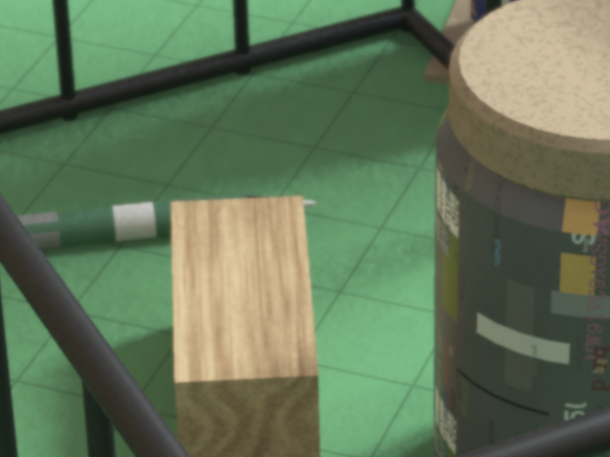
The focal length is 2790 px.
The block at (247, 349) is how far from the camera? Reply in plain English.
Estimated at 62.7 cm.

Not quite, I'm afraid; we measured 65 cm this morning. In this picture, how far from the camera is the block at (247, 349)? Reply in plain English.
The depth is 65 cm.

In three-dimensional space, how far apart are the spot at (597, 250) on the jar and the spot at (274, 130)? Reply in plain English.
I get 22.6 cm.

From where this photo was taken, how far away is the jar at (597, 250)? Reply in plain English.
That's 58.6 cm.

